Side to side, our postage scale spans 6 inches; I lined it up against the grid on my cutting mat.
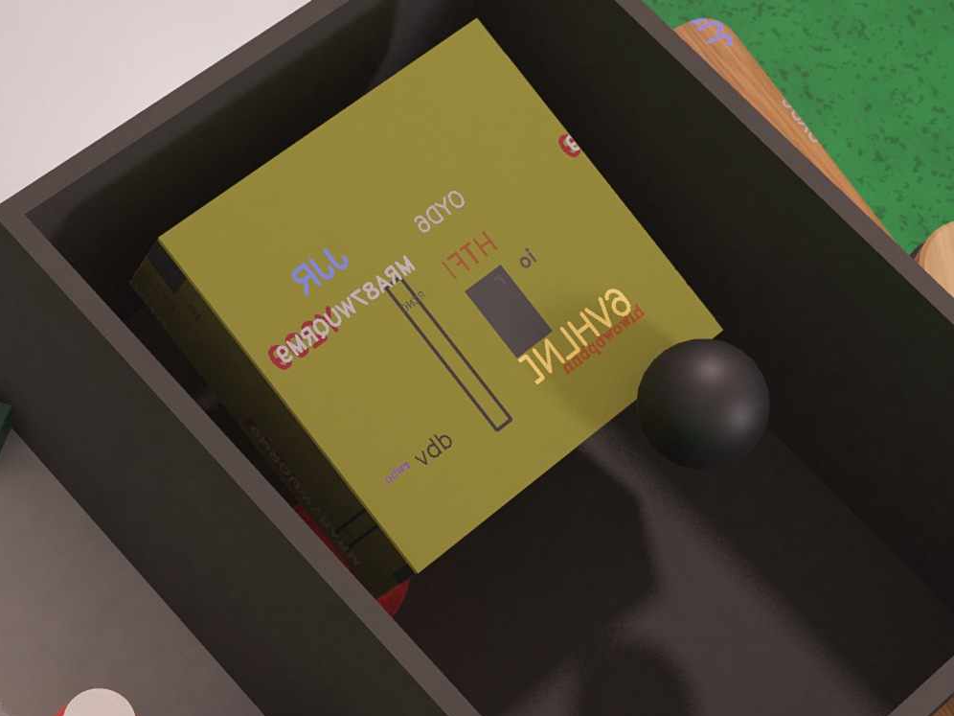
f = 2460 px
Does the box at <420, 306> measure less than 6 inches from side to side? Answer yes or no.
No

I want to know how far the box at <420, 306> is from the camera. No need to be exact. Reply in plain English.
Roughly 41 inches.

